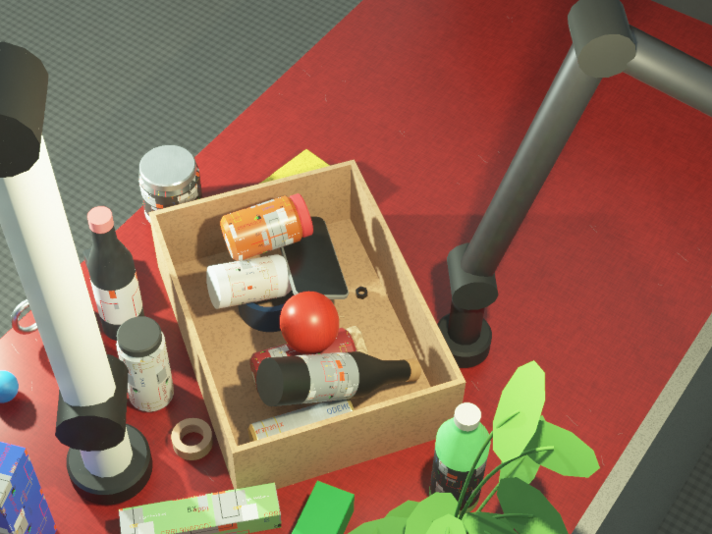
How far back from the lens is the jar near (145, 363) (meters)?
About 1.52 metres.
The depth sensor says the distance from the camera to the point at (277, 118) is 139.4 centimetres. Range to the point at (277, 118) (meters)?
1.394 metres.
